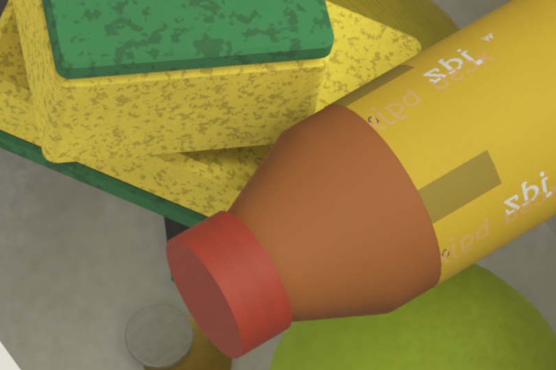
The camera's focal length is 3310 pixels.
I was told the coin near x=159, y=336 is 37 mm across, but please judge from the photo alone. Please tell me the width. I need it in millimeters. 19 mm
